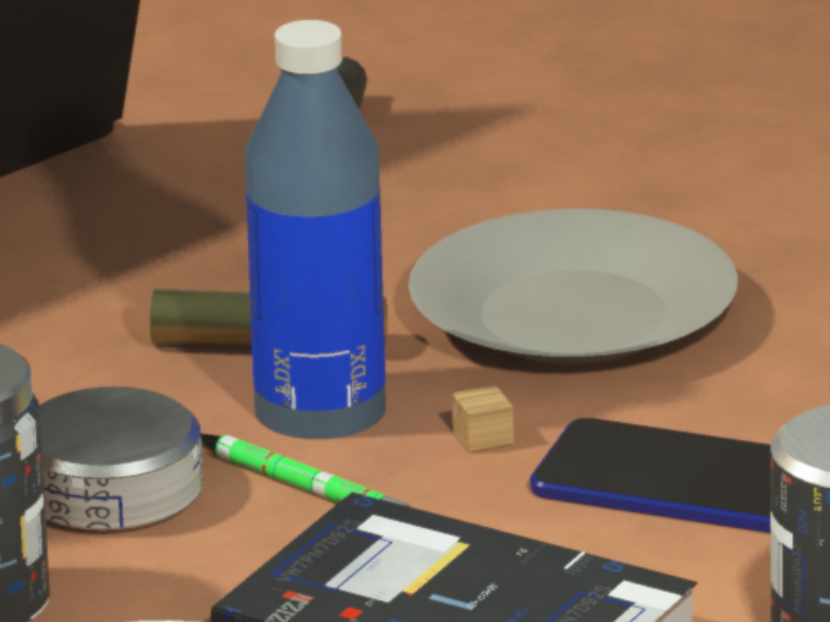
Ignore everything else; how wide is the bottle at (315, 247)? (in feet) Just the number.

0.2

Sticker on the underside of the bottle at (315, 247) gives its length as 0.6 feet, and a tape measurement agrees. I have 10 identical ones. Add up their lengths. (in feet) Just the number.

6

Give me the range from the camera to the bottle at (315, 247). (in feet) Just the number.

9.8

